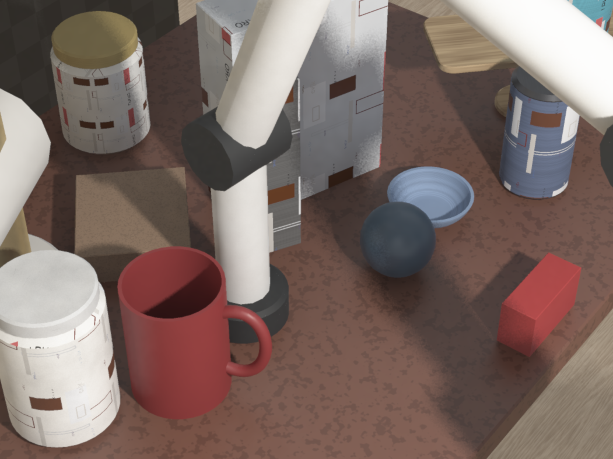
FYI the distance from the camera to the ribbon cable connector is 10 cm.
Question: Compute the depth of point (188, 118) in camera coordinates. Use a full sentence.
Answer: Point (188, 118) sits 131.6 cm from the camera.

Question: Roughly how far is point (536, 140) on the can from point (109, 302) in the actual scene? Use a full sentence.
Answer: The vector from point (536, 140) on the can to point (109, 302) has a length of 41 cm.

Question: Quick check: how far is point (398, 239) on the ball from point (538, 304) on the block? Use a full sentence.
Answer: The straight-line distance between point (398, 239) on the ball and point (538, 304) on the block is 13.1 cm.

